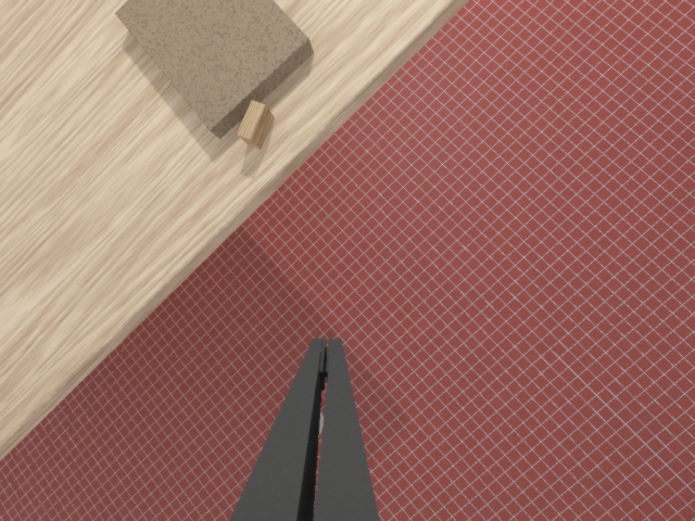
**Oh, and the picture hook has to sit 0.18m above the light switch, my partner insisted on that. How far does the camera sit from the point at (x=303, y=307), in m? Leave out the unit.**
1.121

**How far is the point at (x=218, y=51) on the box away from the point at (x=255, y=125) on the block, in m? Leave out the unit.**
0.111

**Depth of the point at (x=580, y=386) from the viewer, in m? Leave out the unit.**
0.972

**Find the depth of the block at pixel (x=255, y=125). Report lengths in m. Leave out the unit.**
0.338

